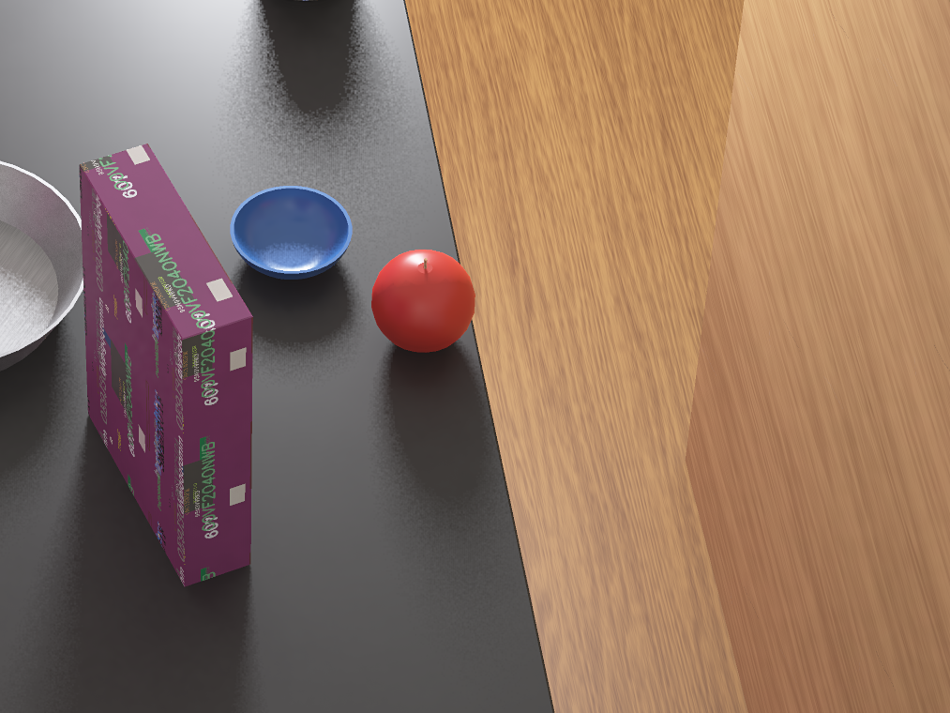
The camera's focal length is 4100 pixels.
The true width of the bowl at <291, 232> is 0.1 m.
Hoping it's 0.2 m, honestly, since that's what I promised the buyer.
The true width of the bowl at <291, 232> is 0.1 m.
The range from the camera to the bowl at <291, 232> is 3.4 m.
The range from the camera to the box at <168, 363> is 3 m.
